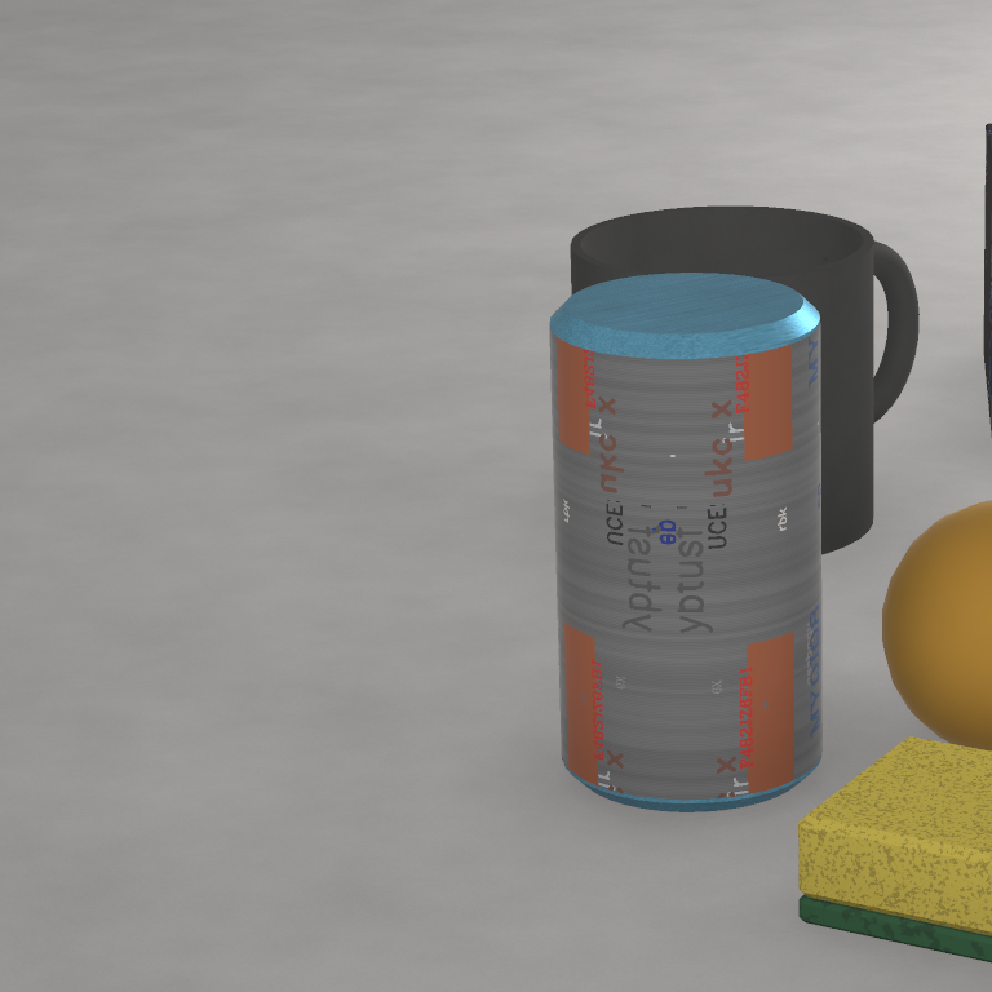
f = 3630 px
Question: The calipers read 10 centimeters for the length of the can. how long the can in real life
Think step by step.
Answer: True size: about 10.0 cm (from the question)
There's nothing to calculate: the length is 10.0 cm.
